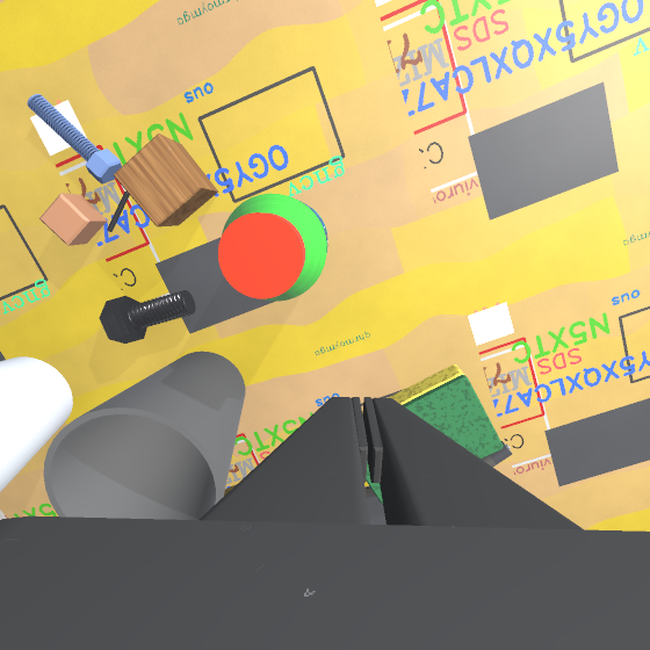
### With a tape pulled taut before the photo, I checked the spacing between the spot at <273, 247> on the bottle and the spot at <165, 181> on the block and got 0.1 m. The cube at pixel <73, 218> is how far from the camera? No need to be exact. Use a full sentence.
The cube at pixel <73, 218> has a depth from the camera of 0.21 m.

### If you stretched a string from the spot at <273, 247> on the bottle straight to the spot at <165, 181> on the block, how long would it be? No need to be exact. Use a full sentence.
A straight line from the spot at <273, 247> on the bottle to the spot at <165, 181> on the block would be 0.1 m long.

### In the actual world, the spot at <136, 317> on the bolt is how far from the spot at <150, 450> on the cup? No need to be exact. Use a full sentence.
A straight line from the spot at <136, 317> on the bolt to the spot at <150, 450> on the cup would be 0.08 m long.

